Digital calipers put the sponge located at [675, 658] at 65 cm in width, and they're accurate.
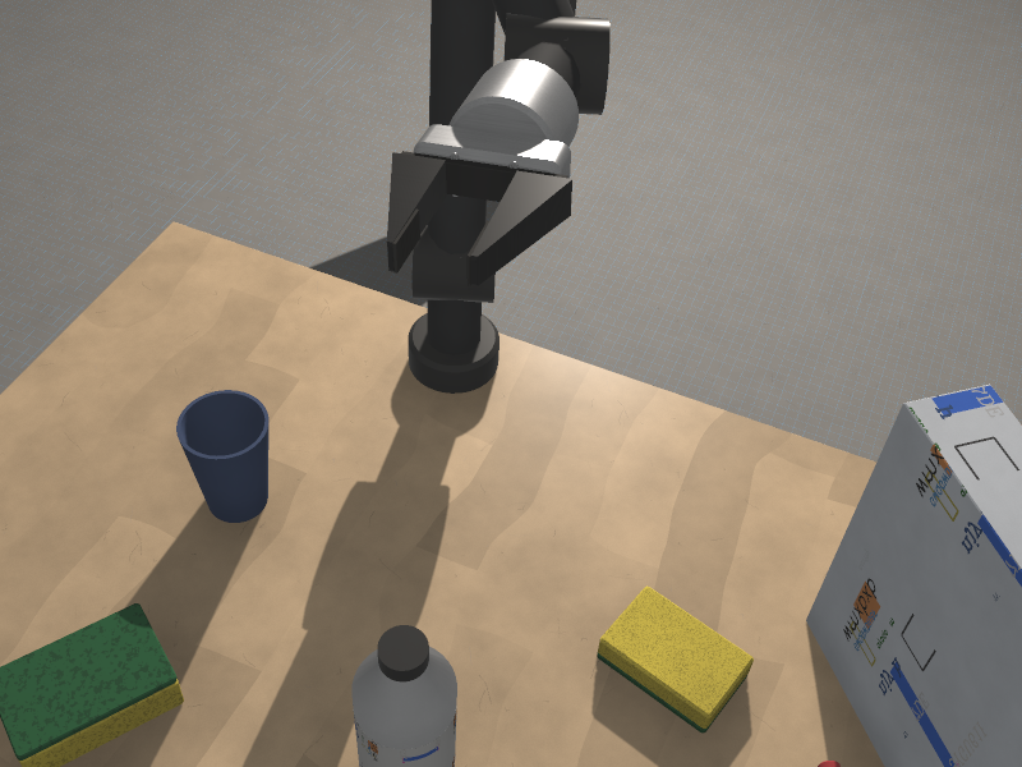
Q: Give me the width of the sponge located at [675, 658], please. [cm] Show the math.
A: 65 cm can't be right, so I'll go by the picture.
Depth ≈ 84.5 cm
Edges: (647, 694), (699, 621)
Apparent span = √((699 - 647)² + (694 - 621)²) = 90 px
Focal length ≈ 1170 px
Actual span = depth × apparent span / focal length = 84.5 × 90 / 1170 = 6.5 cm
